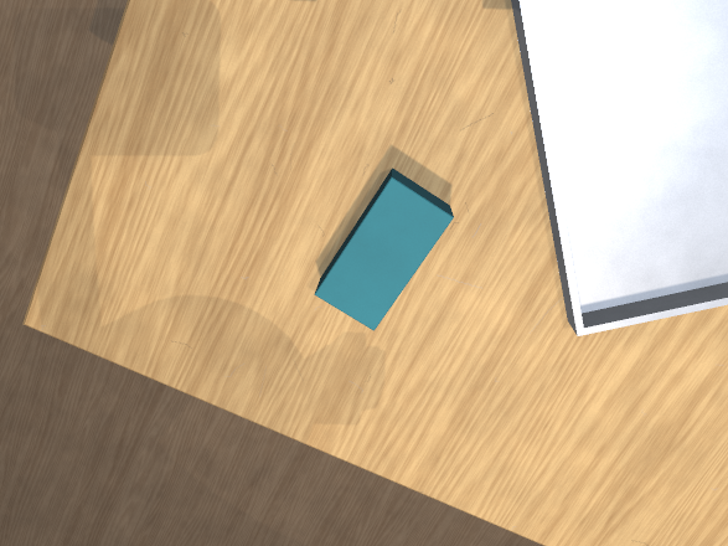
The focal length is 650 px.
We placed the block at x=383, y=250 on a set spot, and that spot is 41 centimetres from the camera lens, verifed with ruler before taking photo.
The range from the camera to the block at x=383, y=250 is 41 centimetres.
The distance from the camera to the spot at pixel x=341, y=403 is 49 centimetres.
